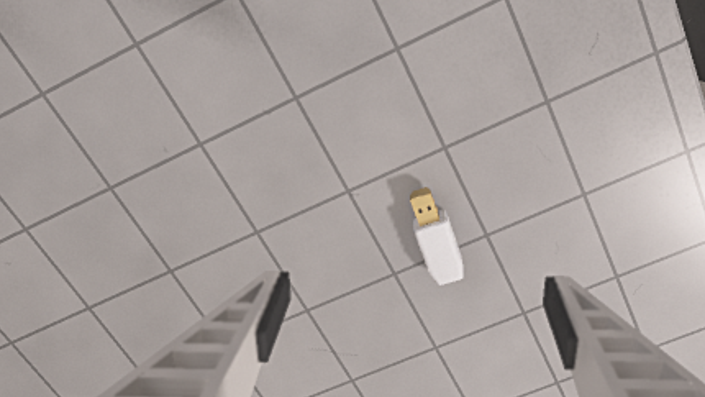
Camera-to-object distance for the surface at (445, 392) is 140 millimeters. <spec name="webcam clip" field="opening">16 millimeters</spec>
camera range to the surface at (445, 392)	140 millimeters.
